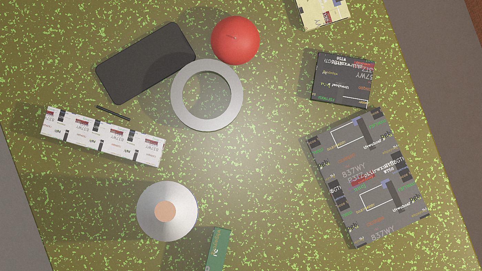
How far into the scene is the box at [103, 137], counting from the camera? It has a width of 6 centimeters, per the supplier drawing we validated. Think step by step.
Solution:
Physical size ≈ 6.0 cm (from the question)
Edge pixels: (99, 151), (107, 122)
Apparent size = sqrt((107 - 99)^2 + (151 - 122)^2) = 30 px
Focal length ≈ 1880 px
Depth = focal length * physical size / apparent size = 1880 * 6.0 / 30 = 376.0 cm
